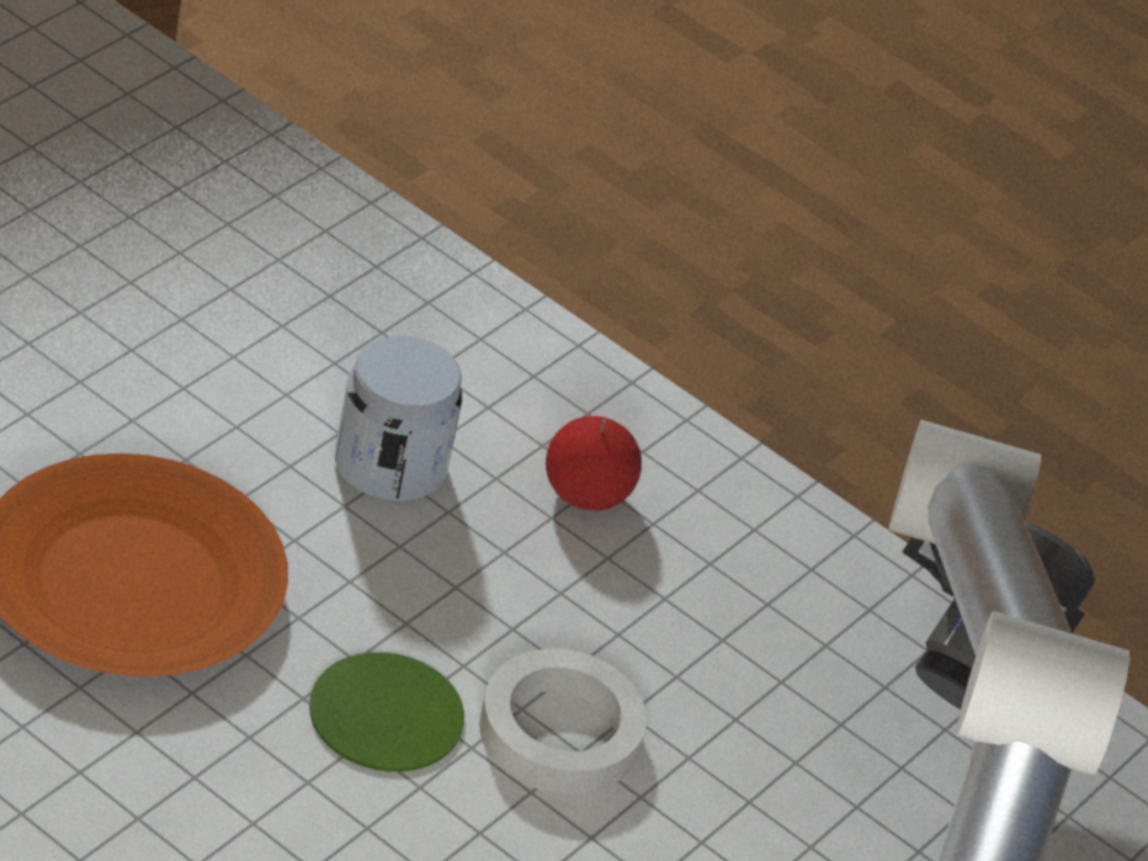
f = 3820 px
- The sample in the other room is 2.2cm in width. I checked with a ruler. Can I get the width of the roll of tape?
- 11cm.
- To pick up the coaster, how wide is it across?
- 10cm.
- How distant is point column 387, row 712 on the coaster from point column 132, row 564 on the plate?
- 21cm.
